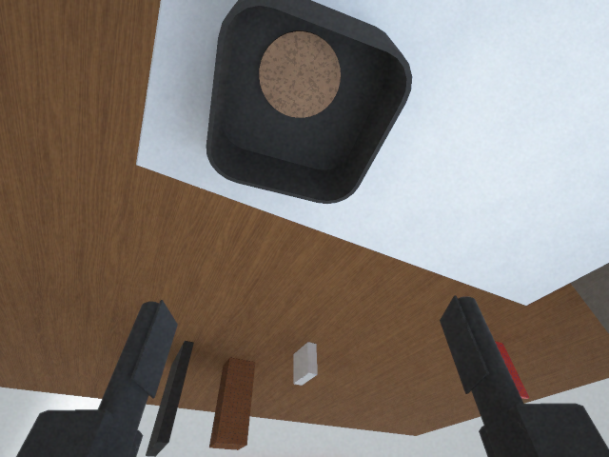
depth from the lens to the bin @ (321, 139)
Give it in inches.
15.4 inches
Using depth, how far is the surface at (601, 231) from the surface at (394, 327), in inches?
82 inches
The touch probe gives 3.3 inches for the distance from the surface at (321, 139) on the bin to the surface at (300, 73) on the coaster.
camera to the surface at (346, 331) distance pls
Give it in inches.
96.5 inches
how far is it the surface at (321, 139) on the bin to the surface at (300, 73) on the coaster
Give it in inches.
3.3 inches
